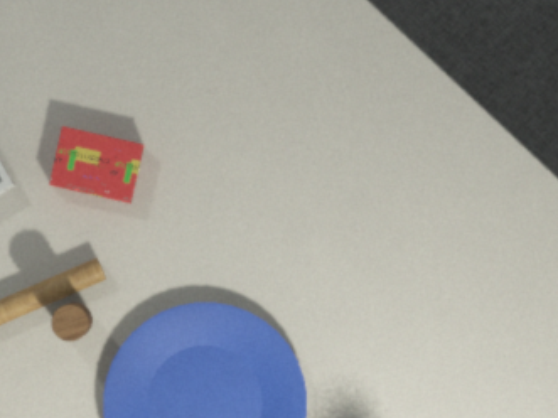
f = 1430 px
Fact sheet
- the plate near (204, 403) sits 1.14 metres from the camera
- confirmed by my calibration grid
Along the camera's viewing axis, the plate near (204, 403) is 1.14 metres out.
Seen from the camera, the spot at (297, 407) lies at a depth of 1.13 metres.
